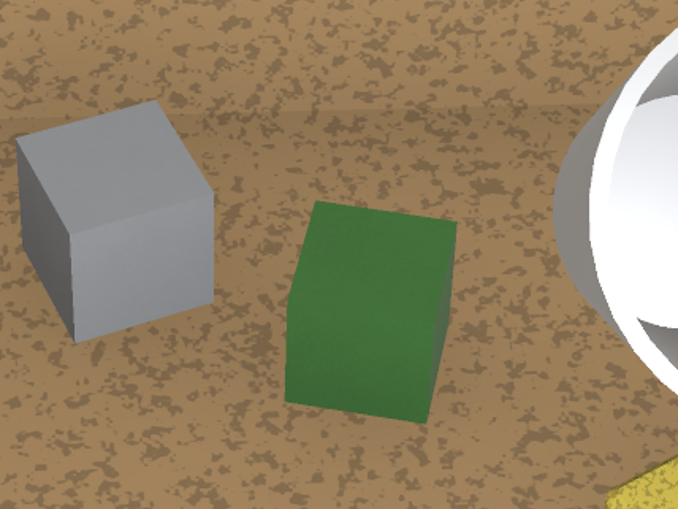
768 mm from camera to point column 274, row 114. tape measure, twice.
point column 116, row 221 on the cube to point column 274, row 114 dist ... 100 mm.
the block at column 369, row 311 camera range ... 664 mm.
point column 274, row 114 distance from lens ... 768 mm.
